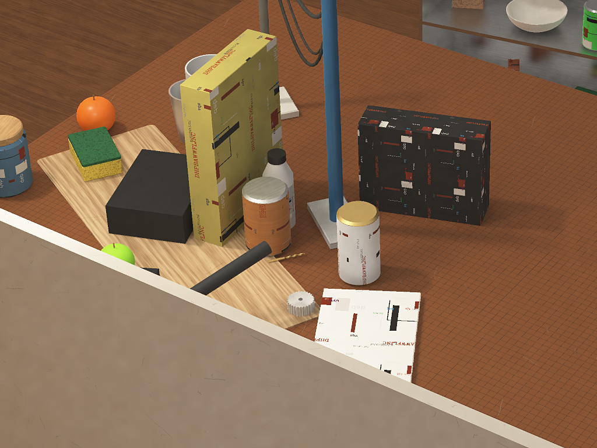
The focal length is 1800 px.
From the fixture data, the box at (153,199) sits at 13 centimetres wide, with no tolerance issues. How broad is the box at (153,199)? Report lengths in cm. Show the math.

True size ≈ 13.0 cm (given)
So the width is 13.0 cm.
